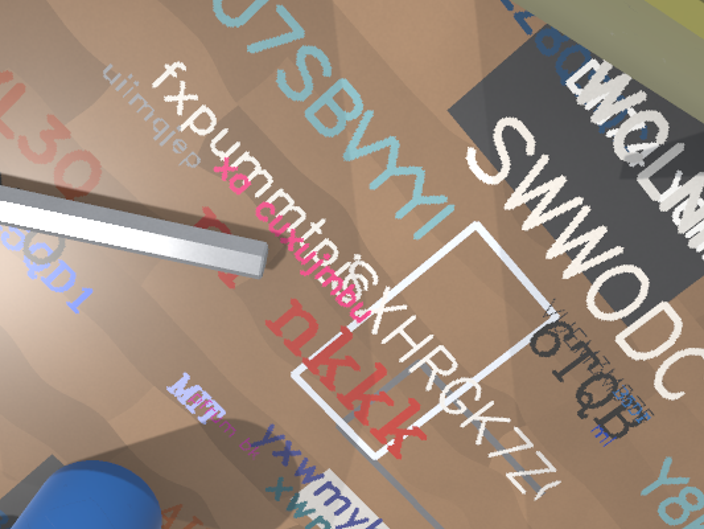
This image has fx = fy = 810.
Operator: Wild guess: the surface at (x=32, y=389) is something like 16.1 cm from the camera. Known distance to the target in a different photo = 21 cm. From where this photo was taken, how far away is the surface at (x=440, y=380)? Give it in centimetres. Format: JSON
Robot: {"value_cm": 21.3}
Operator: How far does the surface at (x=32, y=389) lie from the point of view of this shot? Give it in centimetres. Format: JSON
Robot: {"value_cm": 21.9}
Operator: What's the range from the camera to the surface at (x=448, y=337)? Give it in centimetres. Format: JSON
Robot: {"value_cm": 21}
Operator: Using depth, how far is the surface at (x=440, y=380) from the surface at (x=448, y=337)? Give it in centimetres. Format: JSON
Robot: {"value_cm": 1.2}
